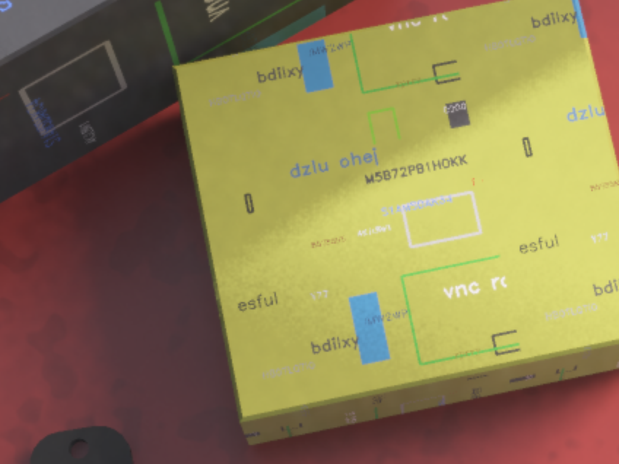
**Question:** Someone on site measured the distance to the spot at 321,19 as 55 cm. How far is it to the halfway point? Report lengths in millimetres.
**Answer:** 275

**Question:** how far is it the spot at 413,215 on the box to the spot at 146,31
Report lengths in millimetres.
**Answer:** 63

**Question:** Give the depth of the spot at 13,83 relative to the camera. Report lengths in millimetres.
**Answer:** 484

